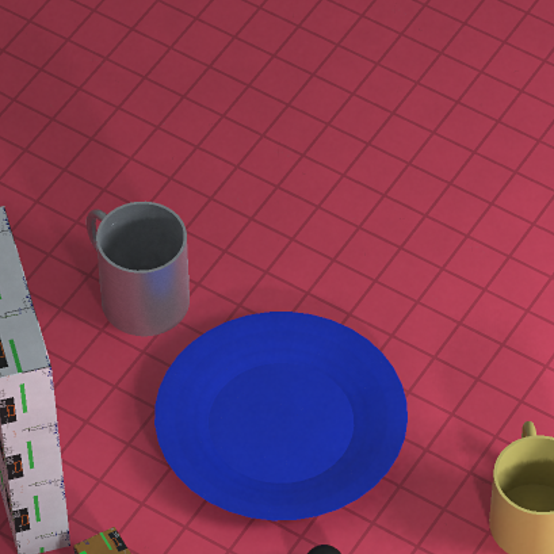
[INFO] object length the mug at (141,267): 0.4 feet
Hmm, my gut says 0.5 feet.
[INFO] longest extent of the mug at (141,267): 0.4 feet
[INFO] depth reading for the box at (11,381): 9.2 feet
